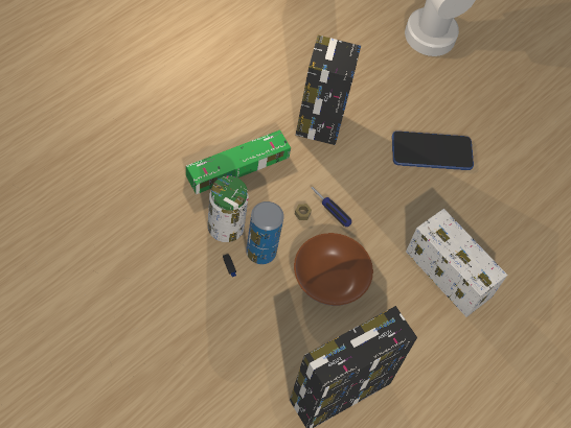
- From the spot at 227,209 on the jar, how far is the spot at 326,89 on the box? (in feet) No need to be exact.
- Around 1ft.
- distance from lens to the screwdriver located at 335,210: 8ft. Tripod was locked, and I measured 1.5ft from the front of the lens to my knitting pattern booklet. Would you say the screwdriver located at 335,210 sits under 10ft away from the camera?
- Yes.
